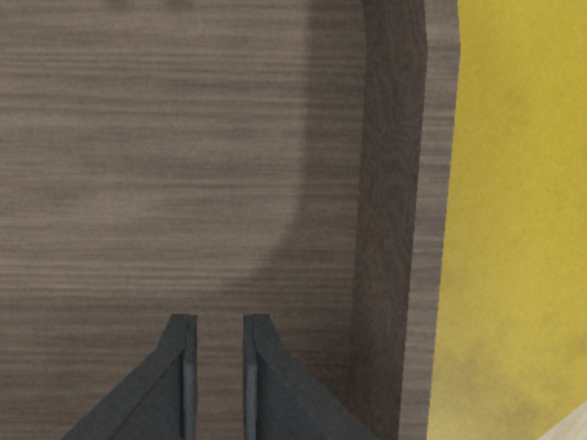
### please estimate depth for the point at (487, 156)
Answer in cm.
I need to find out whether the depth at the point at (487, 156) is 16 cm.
24.8 centimetres

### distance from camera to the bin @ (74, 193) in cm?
23.5 centimetres

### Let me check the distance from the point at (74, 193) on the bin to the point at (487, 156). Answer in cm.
13.3 centimetres

